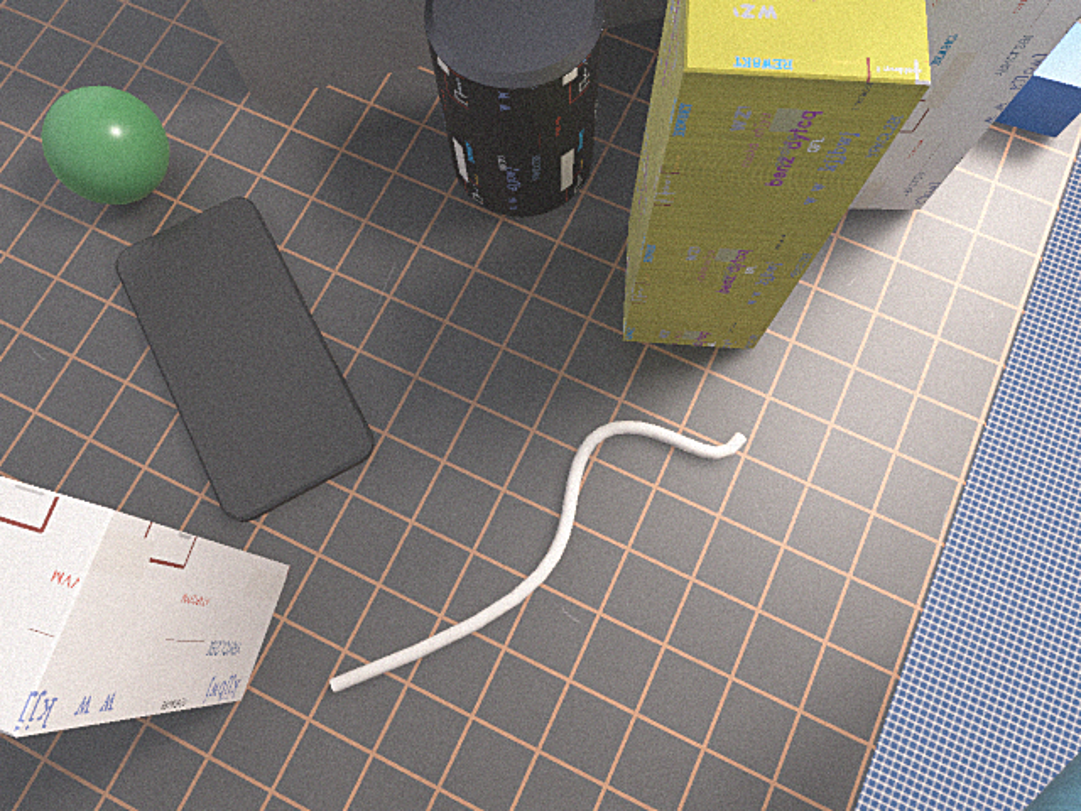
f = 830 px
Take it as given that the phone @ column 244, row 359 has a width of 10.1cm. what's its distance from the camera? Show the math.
Physical size = 10.1 cm (as stated)
Edge pixels: (171, 393), (315, 321)
Apparent size = sqrt((315 - 171)**2 + (393 - 321)**2) = 161 px
Depth = focal length * physical size / apparent size = 830 * 10.1 / 161 = 52.1 cm
